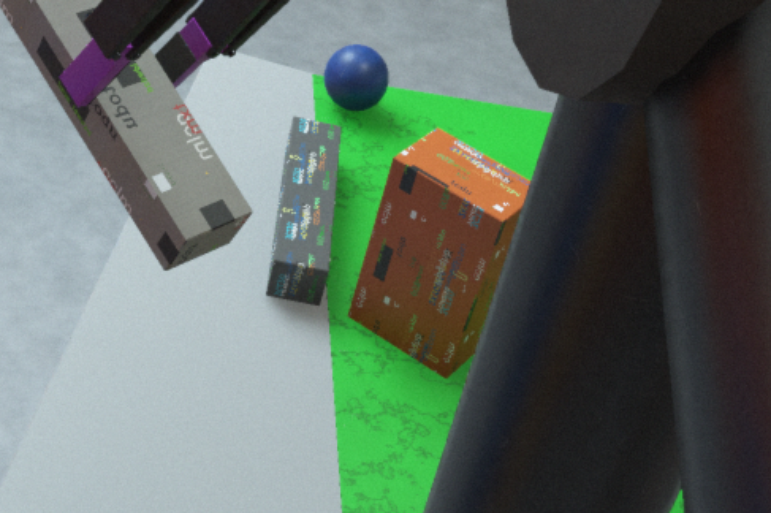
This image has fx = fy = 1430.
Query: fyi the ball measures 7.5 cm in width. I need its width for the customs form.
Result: 7.5 cm
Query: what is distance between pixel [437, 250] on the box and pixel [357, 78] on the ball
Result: 41.3 cm
